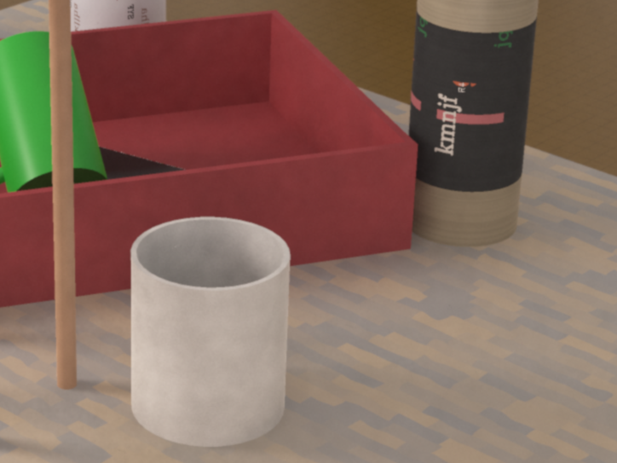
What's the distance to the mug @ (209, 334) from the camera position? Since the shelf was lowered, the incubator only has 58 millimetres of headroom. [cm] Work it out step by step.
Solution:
Physical size ≈ 12.9 cm
Edge pixels: (210, 217), (210, 446)
Size in pixels = 446 - 217 = 229 px
Focal length ≈ 1910 px
Depth = focal length · physical size / size in pixels = 1910 · 12.9 / 229 = 107.6 cm
